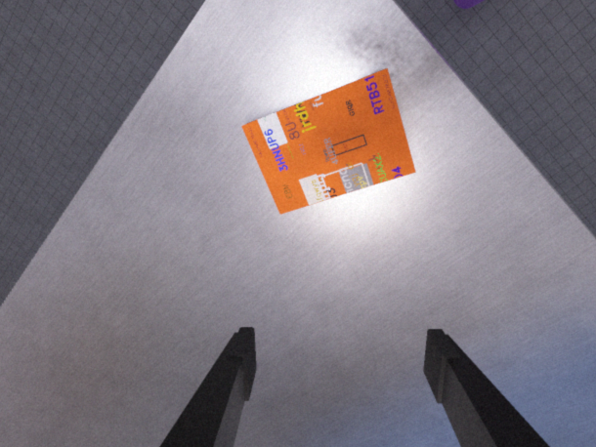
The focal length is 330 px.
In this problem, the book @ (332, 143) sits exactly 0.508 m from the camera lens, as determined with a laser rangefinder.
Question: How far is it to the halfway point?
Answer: 0.254 m

